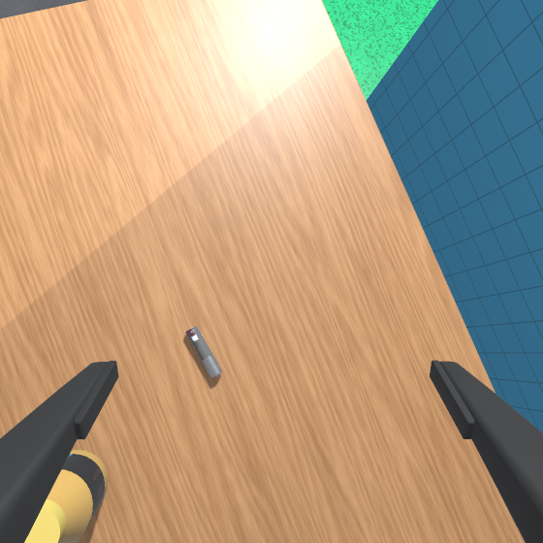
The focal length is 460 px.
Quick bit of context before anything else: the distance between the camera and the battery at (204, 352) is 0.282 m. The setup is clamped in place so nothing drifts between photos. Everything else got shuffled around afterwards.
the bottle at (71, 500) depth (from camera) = 0.209 m.
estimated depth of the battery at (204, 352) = 0.282 m.
